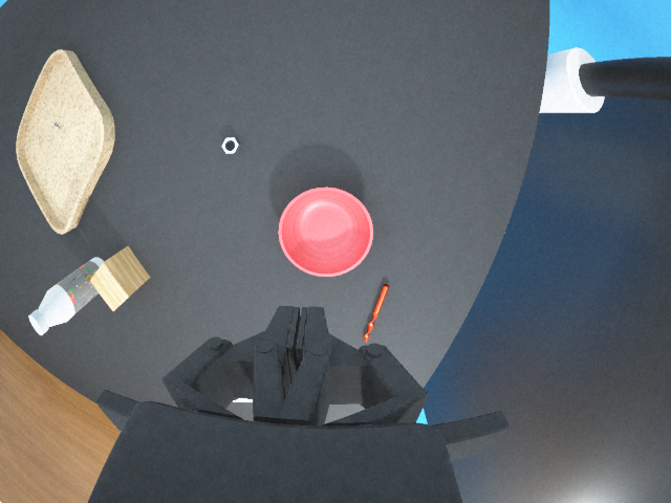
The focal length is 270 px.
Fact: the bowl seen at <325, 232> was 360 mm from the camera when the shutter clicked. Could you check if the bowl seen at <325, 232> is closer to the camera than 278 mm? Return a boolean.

false

